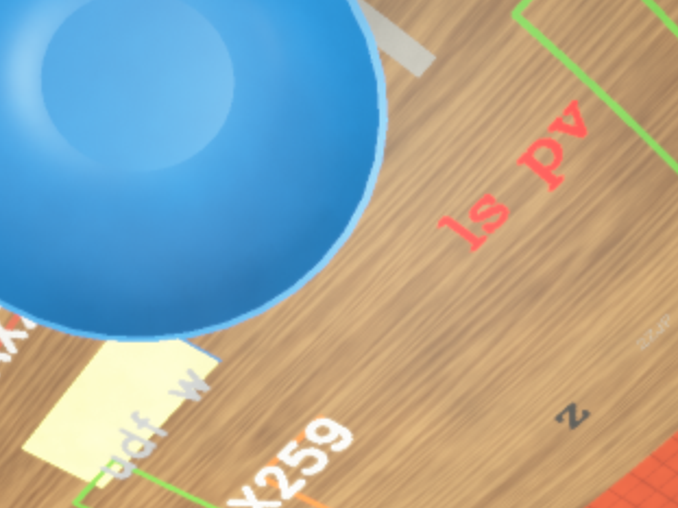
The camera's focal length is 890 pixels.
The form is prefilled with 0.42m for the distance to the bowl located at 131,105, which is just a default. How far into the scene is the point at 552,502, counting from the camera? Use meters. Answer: 0.523 metres
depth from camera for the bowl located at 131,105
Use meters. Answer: 0.357 metres
